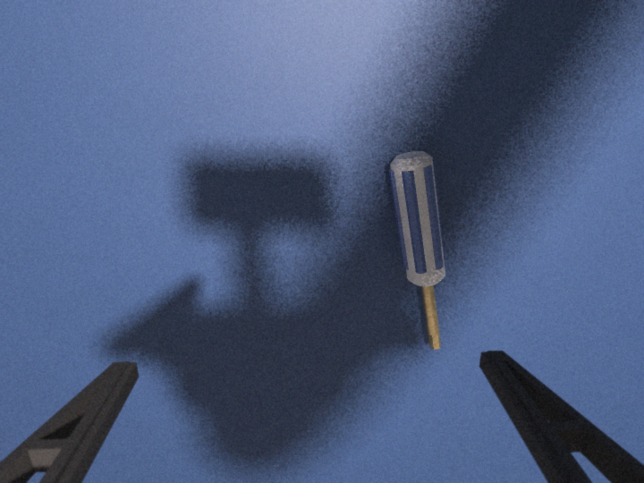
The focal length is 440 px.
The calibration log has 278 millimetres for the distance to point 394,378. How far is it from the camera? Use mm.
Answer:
278 millimetres
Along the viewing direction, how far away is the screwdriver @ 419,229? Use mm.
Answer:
218 millimetres
